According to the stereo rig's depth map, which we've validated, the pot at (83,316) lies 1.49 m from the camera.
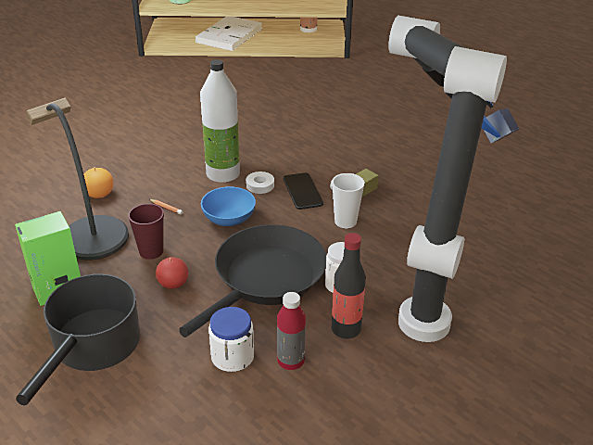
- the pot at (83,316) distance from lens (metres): 1.49
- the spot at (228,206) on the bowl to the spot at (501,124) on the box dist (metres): 0.67
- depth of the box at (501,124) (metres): 1.69
